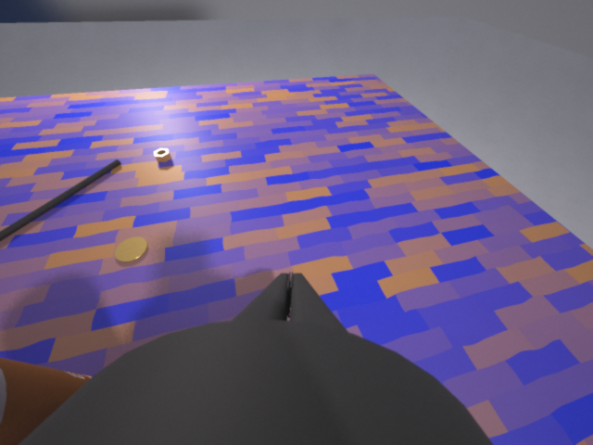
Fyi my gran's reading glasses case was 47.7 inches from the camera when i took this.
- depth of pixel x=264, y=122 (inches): 14.1
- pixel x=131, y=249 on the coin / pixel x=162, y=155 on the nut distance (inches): 5.2
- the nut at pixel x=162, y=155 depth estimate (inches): 11.2
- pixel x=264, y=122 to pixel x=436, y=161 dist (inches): 9.8
